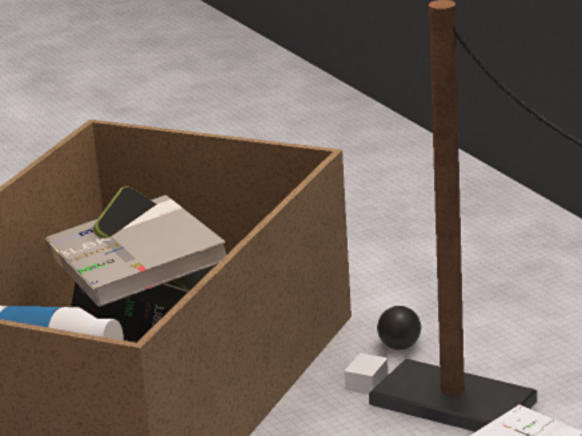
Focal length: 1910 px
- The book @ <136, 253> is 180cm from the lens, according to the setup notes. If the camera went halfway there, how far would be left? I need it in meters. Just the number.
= 0.9
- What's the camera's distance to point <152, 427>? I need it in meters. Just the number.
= 1.6
